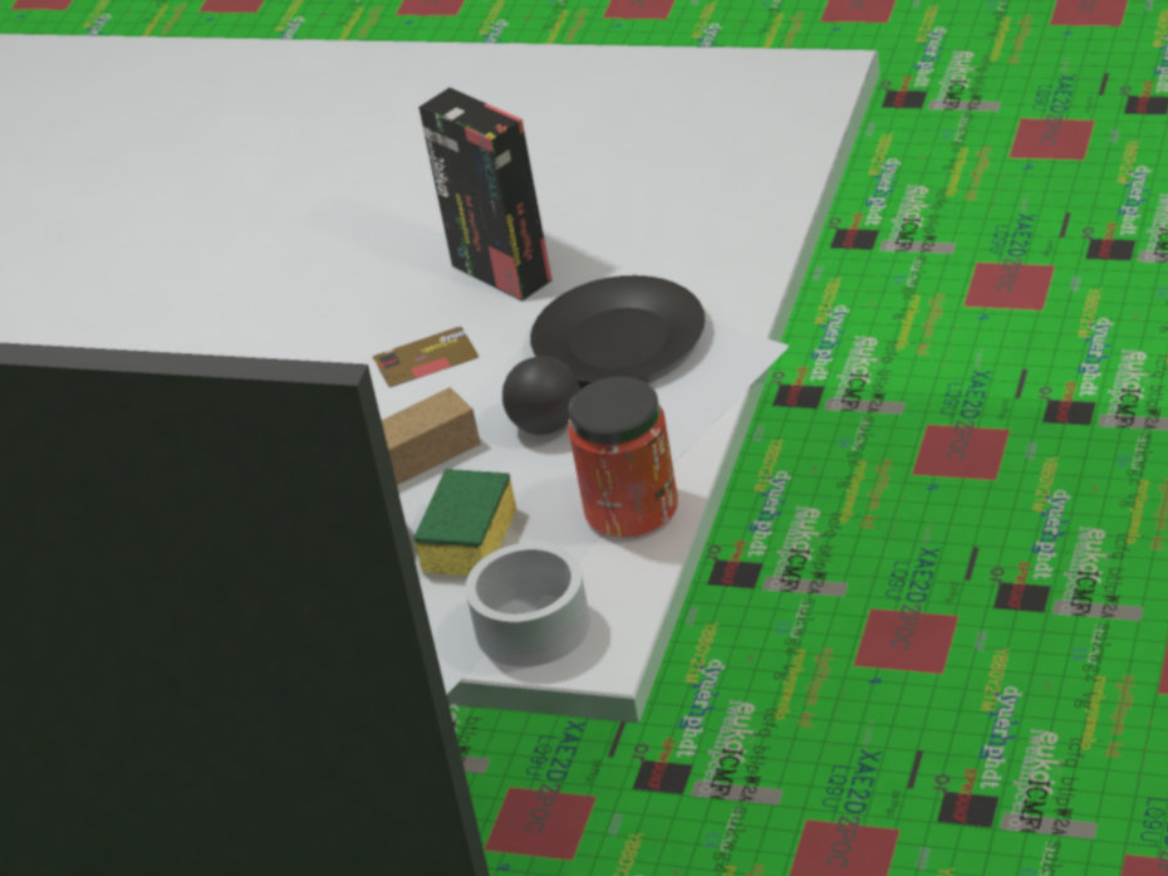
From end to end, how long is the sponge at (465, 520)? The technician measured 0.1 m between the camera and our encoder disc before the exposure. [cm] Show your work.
Distance ≈ 246.7 cm
Edges: (443, 573), (487, 471)
Apparent size = √((487 − 443)² + (573 − 471)²) = 111 px
Focal length ≈ 3030 px
Real size = distance × apparent size / focal length = 246.7 × 111 / 3030 = 9.0 cm
